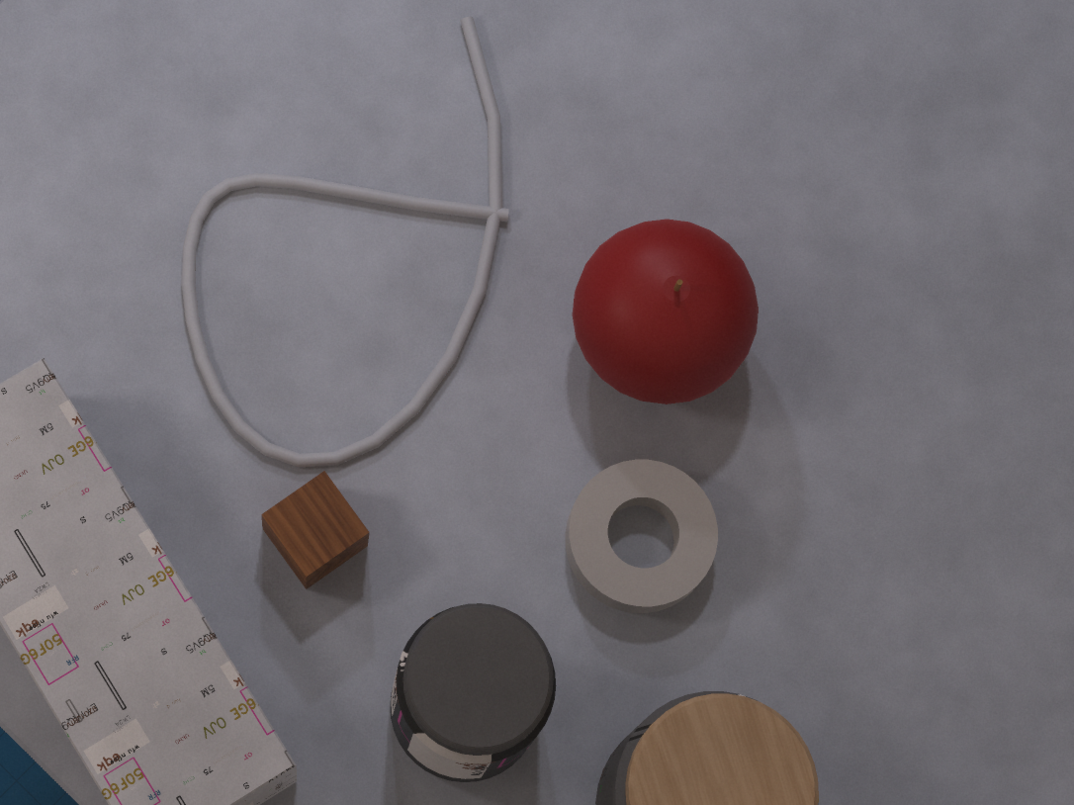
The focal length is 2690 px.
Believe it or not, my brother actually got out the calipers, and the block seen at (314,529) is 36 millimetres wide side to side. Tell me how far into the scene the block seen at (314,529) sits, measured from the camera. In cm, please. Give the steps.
True span = 3.6 cm (as stated)
Edges: (281, 553), (349, 505)
Apparent span = sqrt((349 - 281)^2 + (553 - 505)^2) = 83 px
Depth = focal length * true span / apparent span = 2690 * 3.6 / 83 = 116.7 cm
